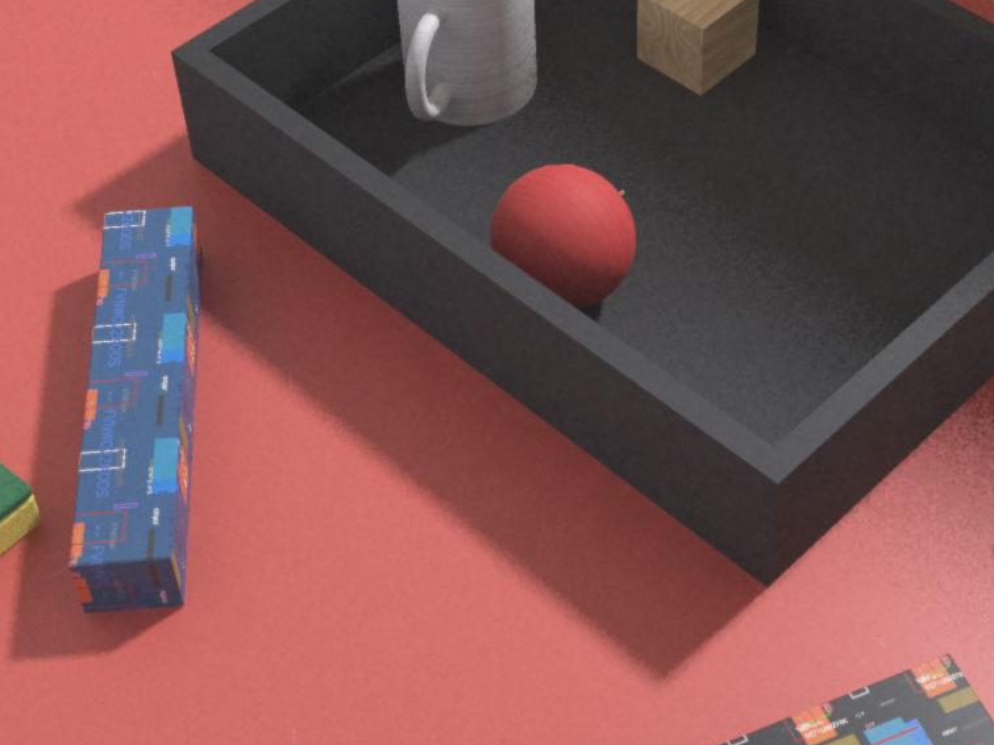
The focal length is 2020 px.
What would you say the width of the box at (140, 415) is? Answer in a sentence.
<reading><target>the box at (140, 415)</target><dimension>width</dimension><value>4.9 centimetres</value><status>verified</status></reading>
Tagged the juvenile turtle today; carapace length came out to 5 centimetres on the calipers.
That's given as 4.9 centimetres.
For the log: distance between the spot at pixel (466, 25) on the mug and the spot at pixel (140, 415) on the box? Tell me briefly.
Straight line: 26.7 centimetres.
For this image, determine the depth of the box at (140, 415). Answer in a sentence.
The camera is 90.3 centimetres from the box at (140, 415).
